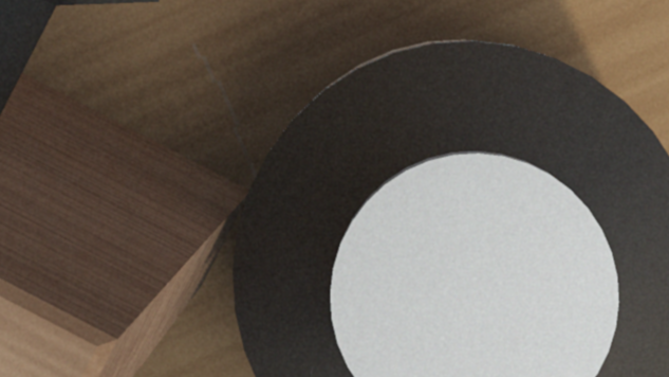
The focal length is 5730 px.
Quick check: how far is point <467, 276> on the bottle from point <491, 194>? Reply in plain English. It comes to 0.9 centimeters.
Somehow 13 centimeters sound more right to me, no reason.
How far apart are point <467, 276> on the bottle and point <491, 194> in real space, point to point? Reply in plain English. Roughly 0.9 centimeters in a straight line.
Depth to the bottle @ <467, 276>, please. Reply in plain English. It's about 59.7 centimeters away.
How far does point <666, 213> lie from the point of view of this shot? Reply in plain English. I'd estimate 63.8 centimeters.
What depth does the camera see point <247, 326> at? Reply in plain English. Looks like 64.4 centimeters.
